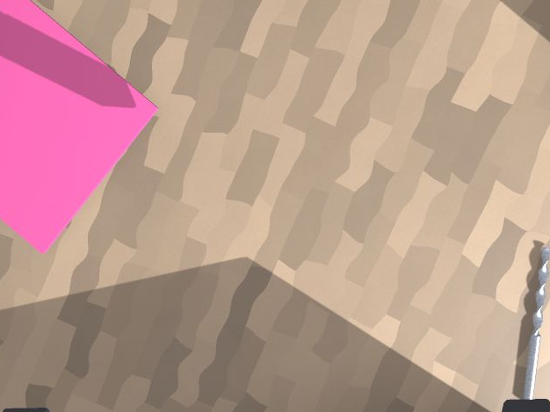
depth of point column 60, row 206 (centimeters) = 18.2
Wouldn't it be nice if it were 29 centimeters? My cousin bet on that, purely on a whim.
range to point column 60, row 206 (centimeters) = 18.2
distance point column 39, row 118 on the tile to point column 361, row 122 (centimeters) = 11.2
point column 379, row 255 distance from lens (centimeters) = 17.7
